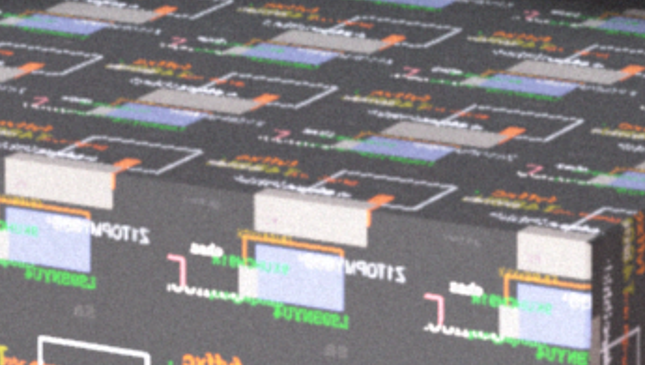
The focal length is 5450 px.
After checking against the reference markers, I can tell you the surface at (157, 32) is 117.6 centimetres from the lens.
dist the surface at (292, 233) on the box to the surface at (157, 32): 13.6 centimetres
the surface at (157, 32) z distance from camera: 117.6 centimetres
